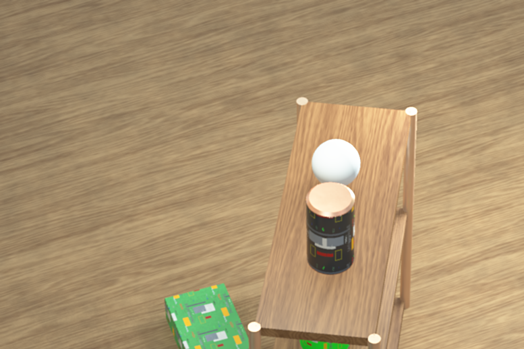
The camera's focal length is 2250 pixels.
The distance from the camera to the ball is 3.17 metres.
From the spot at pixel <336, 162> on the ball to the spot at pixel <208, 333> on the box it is 0.48 metres.
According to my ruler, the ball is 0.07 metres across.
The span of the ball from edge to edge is 0.07 metres.
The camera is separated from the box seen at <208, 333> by 3.7 metres.
